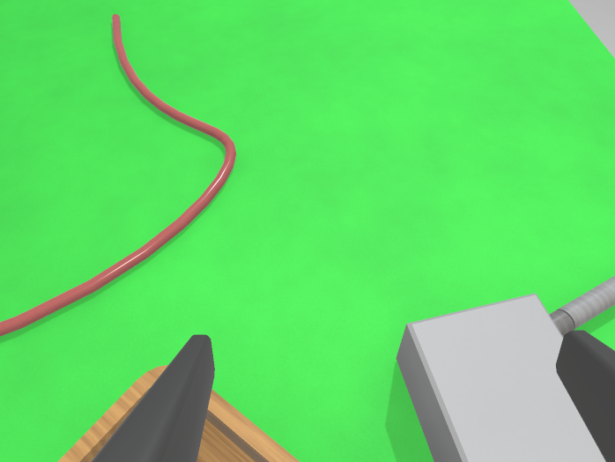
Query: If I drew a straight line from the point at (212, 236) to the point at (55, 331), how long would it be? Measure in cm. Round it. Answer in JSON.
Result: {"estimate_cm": 8}
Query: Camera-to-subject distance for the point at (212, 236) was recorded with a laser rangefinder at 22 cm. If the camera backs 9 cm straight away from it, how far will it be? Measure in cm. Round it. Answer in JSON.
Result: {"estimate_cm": 31}
